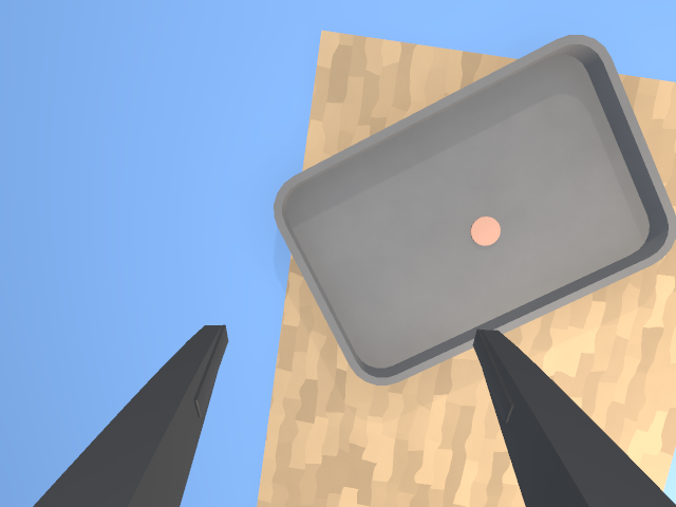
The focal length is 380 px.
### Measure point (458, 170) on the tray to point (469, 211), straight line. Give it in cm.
3 cm

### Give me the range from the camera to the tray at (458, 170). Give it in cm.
27.2 cm

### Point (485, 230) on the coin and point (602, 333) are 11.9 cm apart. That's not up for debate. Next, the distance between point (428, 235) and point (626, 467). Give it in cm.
19.8 cm

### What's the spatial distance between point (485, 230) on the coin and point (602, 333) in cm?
11.9 cm

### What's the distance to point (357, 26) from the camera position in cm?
26.7 cm

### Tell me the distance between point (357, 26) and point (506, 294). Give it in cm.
21.7 cm

